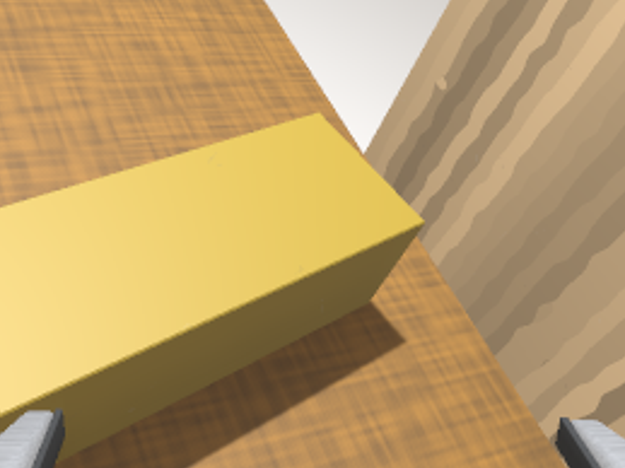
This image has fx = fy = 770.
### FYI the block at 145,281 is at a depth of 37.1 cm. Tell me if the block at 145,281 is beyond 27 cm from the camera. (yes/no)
yes

